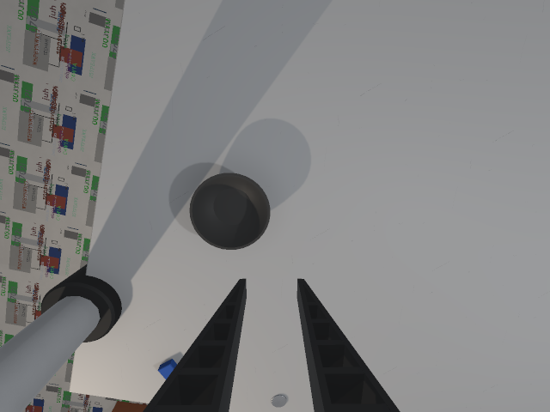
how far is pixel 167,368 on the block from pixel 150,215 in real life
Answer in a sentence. In the real scene, pixel 167,368 on the block and pixel 150,215 are separated by 227 mm, point to point.
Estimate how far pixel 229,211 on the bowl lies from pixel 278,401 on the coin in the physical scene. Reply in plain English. Straight-line distance, pixel 278,401 on the coin to pixel 229,211 on the bowl: 325 mm.
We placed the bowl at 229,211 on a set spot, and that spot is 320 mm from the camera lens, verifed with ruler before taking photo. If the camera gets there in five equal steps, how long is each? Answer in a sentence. That would be 64 mm.
